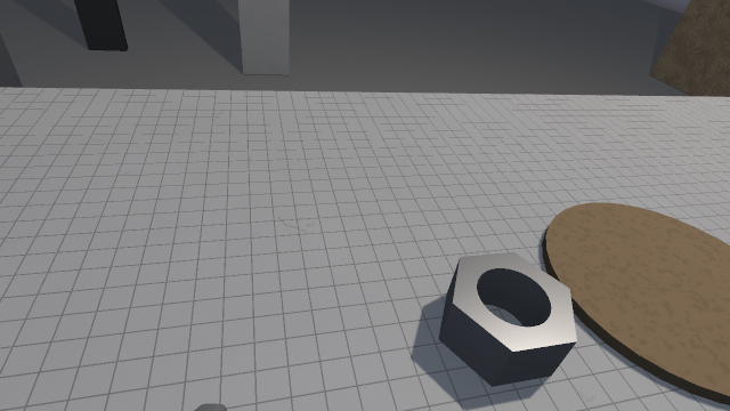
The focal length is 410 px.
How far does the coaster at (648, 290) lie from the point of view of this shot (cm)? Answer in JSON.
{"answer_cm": 13.9}
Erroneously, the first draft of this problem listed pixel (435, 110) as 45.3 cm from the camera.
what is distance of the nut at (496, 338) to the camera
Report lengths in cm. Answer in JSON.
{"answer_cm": 10.1}
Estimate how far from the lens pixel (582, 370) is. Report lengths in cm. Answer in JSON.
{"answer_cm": 11.6}
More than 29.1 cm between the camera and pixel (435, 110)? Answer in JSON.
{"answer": false}
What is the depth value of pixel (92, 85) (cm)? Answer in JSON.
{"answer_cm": 155}
